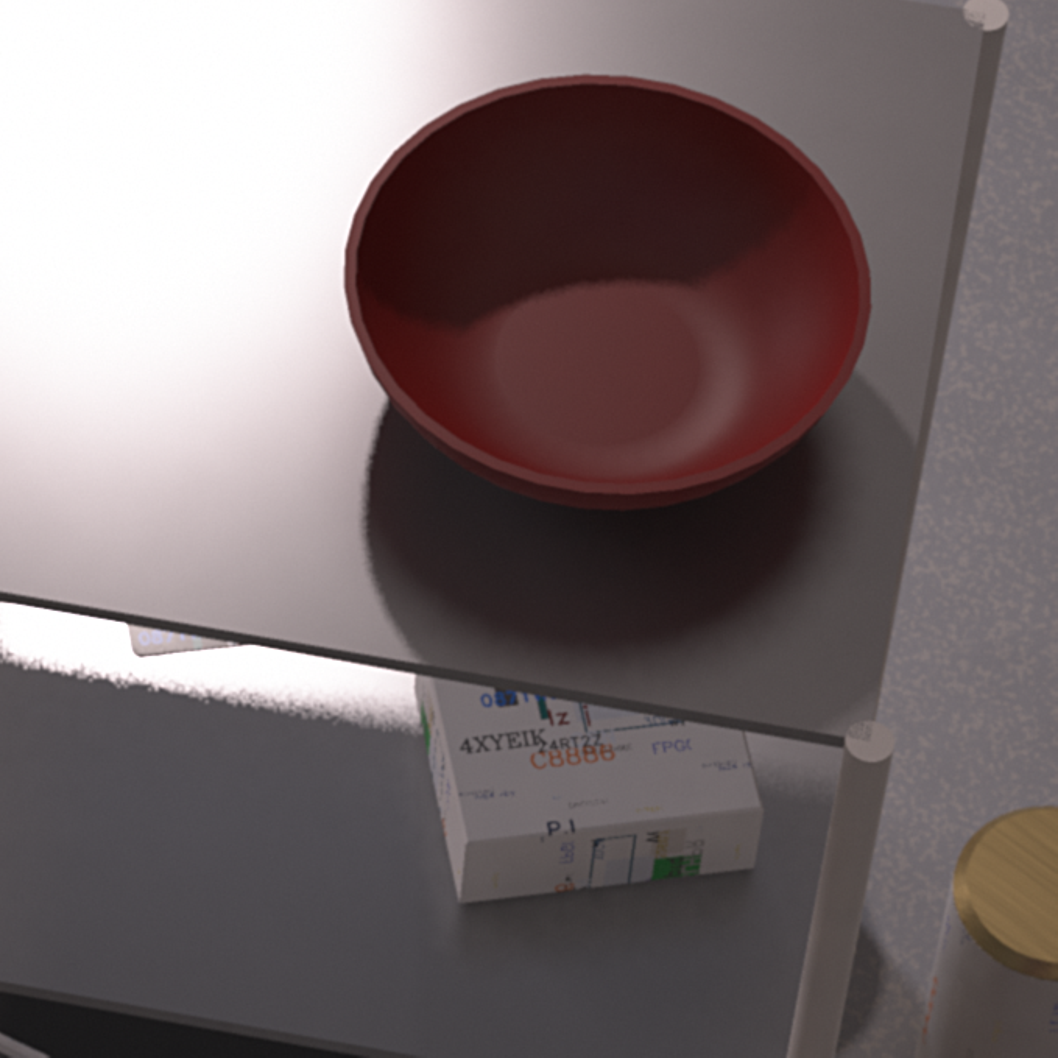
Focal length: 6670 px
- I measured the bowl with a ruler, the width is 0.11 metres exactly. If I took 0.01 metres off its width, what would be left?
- That comes to 0.1 metres.
